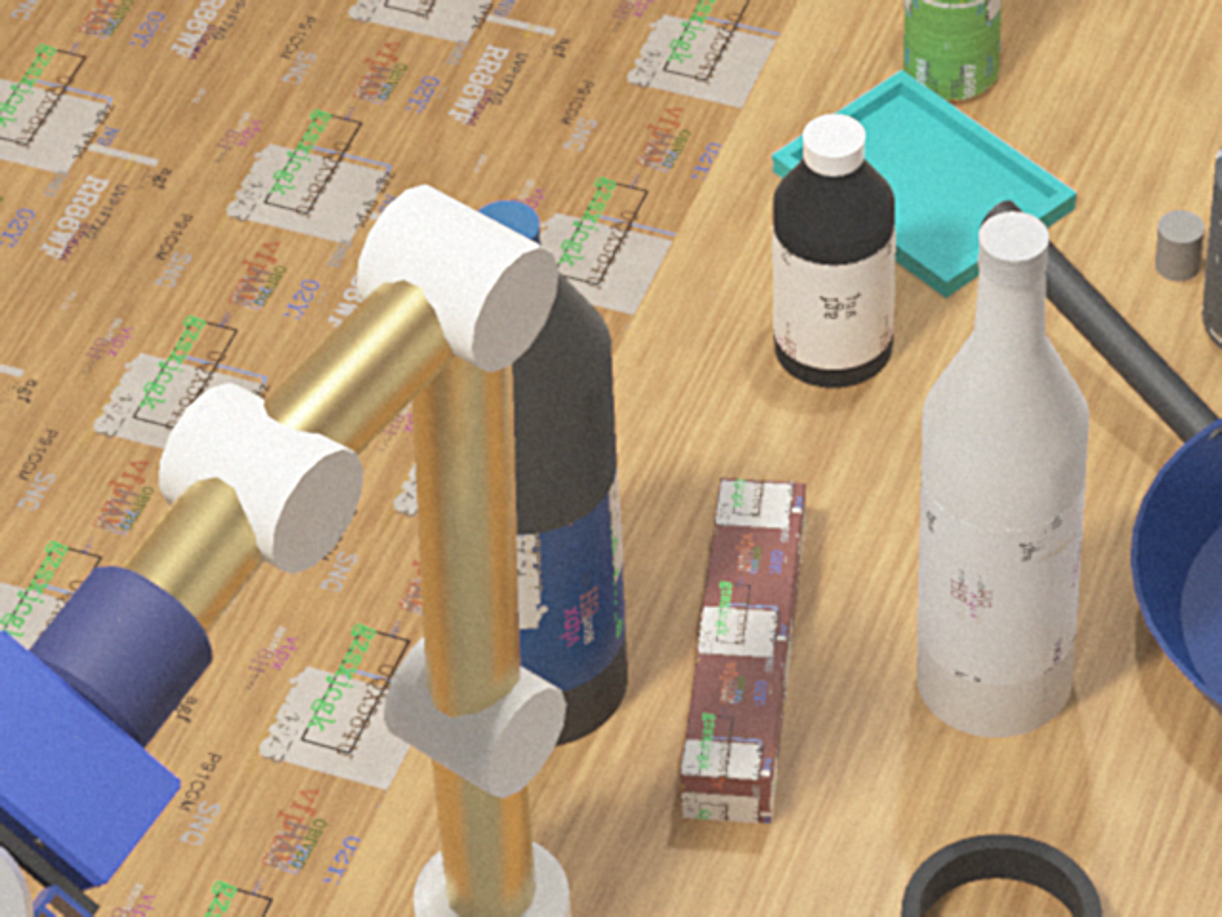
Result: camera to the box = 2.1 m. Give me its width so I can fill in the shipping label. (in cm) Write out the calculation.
Depth ~ 210.0 cm (given)
Opposite edges: (697, 644), (790, 655)
Size in pixels = sqrt((790 - 697)**2 + (655 - 644)**2) = 94 px
Focal length ~ 4440 px
Actual size = depth * size in pixels / focal length = 210.0 * 94 / 4440 = 4.4 cm
